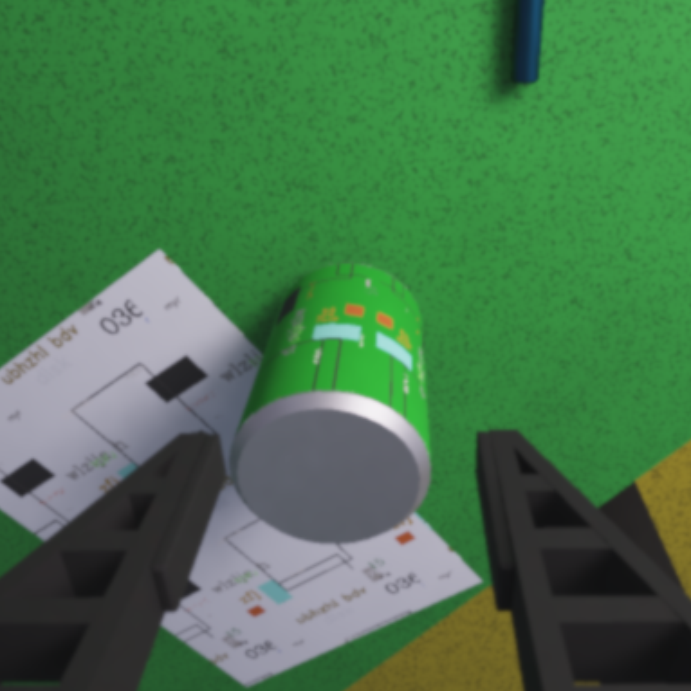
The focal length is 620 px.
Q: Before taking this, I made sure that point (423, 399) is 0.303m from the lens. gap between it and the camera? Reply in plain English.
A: Relative to the camera, point (423, 399) sits at a depth of 0.303m.
